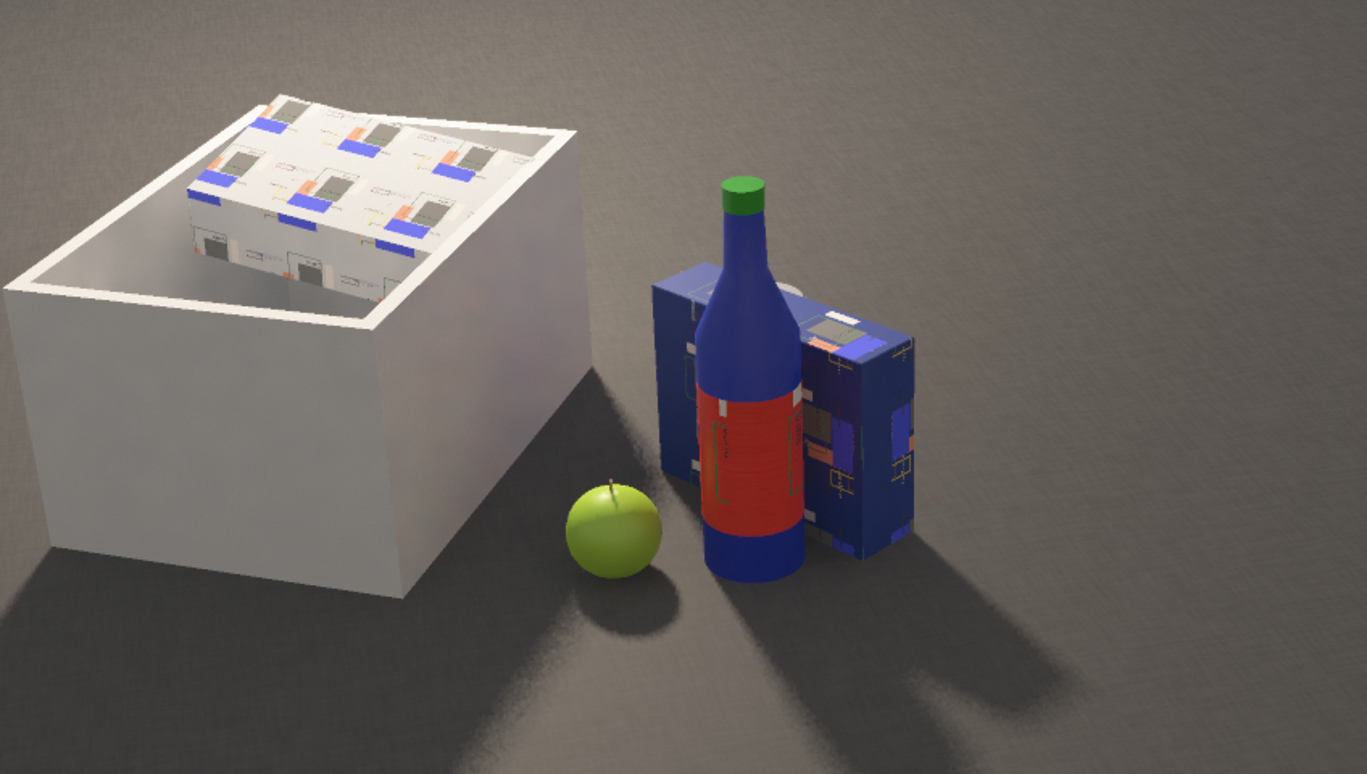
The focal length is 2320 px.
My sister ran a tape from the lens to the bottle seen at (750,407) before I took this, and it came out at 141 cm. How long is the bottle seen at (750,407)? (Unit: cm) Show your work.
Distance = 141.0 cm (your figure)
Edge pixels: (744, 176), (753, 582)
Span in the image = √((753 - 744)² + (582 - 176)²) = 406 px
Actual span = distance × span in the image / focal length = 141.0 × 406 / 2320 = 24.7 cm
